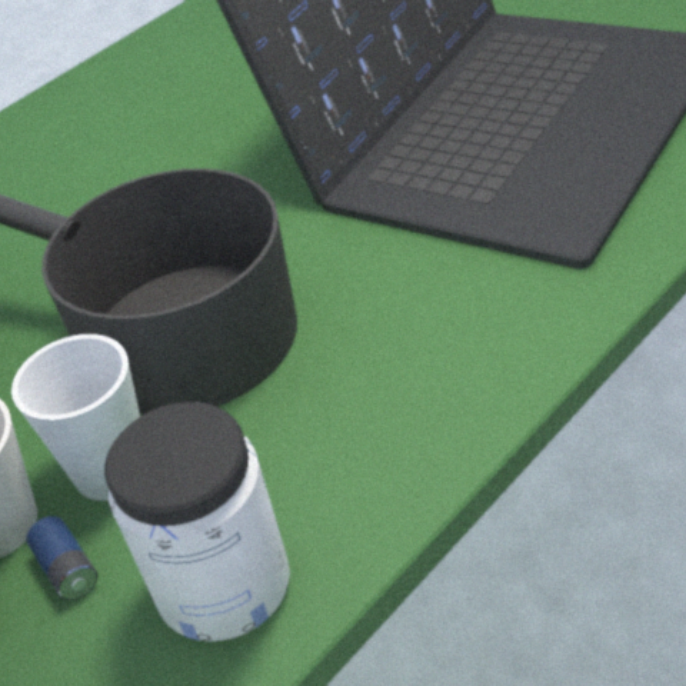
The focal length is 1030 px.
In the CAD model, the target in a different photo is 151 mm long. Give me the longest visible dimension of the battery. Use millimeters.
I'd put the battery at 55 mm.

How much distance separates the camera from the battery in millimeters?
It's about 619 mm away.

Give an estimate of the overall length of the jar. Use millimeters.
Approximately 135 mm.

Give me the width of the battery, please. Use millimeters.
Something like 25 mm.

